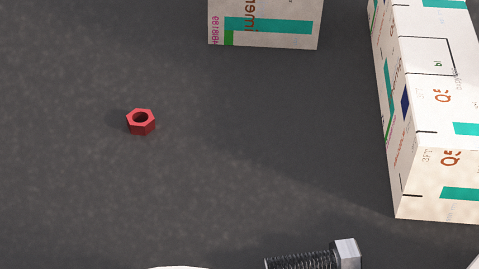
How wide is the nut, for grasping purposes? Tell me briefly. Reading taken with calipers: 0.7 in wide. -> No need to estimate: it's 0.7 in.
